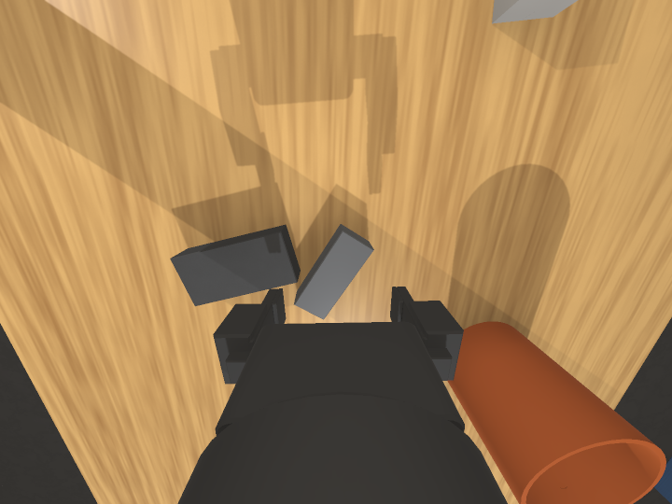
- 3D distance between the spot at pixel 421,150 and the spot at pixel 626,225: 18.5 cm
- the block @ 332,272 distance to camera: 16.4 cm
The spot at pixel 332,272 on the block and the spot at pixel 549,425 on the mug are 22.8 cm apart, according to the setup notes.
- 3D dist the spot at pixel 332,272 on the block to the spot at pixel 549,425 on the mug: 22.8 cm
